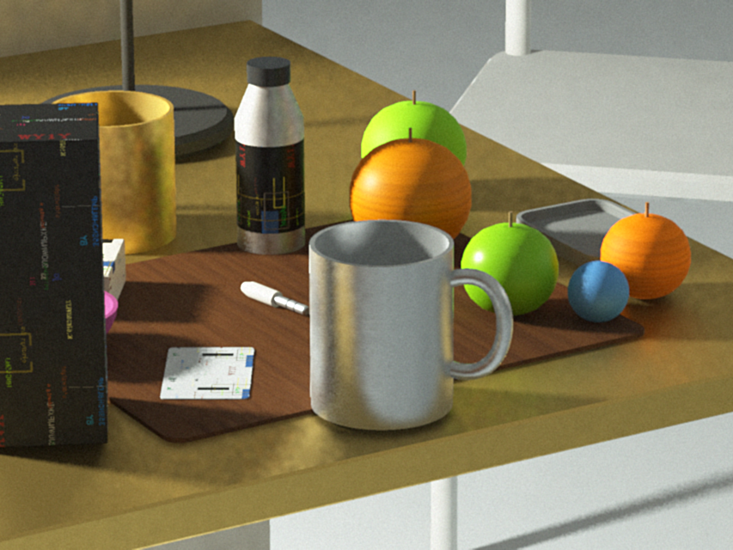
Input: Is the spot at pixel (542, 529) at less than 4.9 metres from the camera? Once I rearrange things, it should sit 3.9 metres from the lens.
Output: Yes.
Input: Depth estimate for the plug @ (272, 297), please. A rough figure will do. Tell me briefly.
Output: 2.1 metres or so.
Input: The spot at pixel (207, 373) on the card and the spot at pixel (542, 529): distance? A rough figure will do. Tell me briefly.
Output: 1.6 metres
